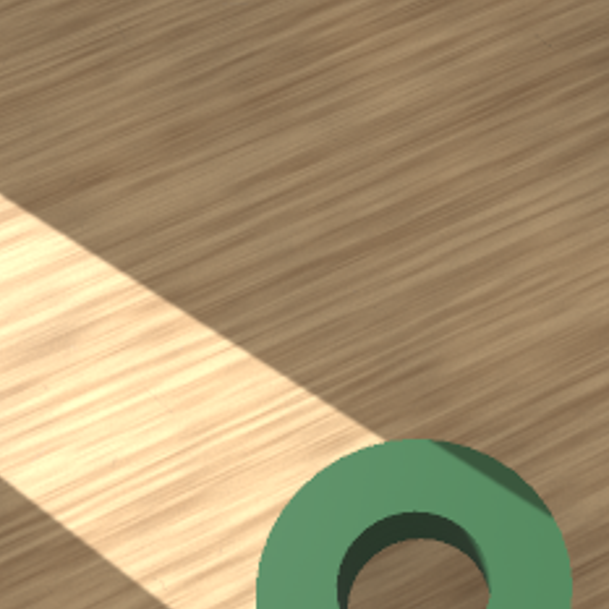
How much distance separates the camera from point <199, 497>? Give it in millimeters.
259 millimetres.
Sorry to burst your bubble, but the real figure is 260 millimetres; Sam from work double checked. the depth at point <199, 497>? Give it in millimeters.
260 millimetres.
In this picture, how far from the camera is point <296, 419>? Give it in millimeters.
266 millimetres.
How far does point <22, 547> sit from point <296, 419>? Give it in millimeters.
70 millimetres.
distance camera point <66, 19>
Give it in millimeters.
341 millimetres.
